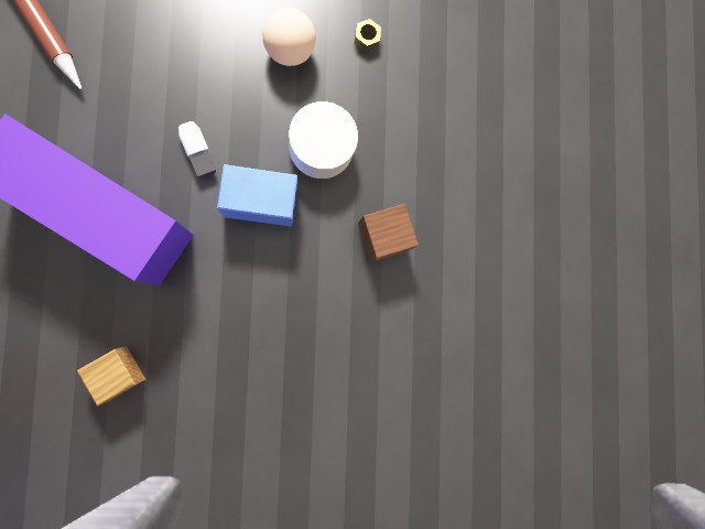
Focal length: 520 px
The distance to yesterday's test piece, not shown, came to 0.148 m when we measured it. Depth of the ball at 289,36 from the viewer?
Looks like 0.371 m.
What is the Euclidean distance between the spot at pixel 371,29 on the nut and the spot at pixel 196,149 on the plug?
My estimate is 0.168 m.
